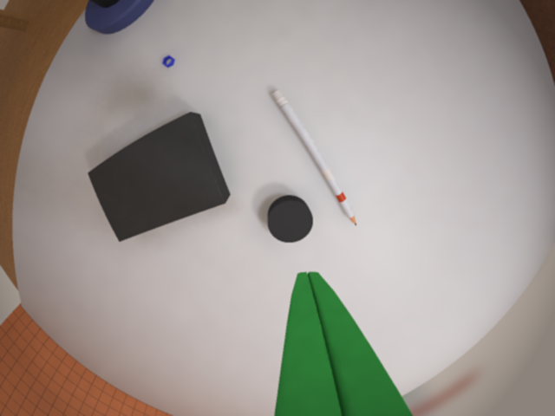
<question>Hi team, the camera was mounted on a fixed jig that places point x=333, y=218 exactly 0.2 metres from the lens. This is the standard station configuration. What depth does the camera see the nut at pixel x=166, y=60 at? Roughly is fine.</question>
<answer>It's 0.14 metres away.</answer>
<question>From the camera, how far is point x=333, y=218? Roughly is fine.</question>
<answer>That's 0.2 metres.</answer>
